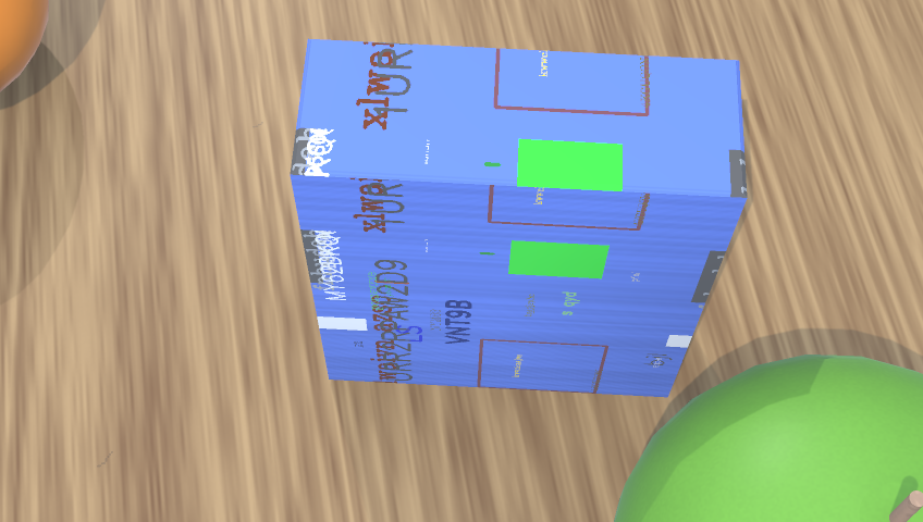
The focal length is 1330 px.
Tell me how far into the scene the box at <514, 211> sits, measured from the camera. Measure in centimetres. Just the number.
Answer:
22.8
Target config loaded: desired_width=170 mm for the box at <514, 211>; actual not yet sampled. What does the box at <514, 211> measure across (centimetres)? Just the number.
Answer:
7.6
